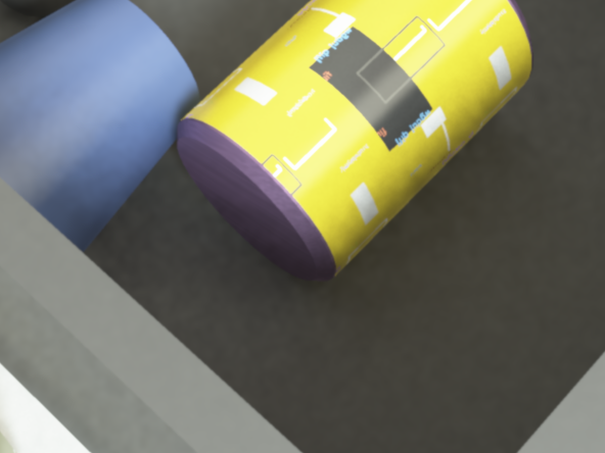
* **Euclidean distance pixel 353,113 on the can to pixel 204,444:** 16.7 cm
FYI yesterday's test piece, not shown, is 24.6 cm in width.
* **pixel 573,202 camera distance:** 43.9 cm
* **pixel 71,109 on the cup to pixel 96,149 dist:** 1.5 cm
